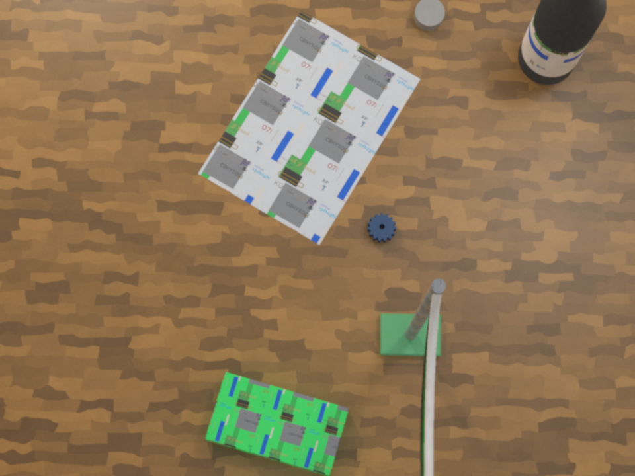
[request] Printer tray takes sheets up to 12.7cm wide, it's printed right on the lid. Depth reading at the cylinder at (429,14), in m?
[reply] 2.29m.
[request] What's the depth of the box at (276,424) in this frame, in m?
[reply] 2.15m.
